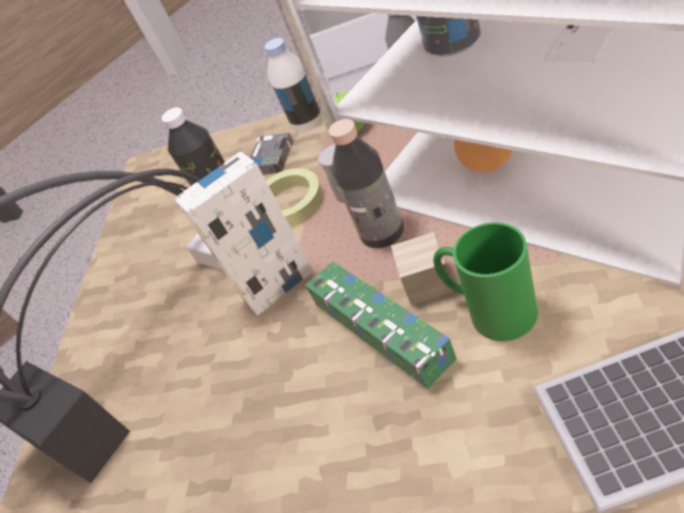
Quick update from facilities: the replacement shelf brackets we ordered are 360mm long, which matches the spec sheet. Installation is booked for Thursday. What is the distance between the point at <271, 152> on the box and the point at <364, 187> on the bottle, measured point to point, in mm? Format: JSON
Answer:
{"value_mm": 310}
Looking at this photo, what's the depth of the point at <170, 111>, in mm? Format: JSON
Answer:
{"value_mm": 935}
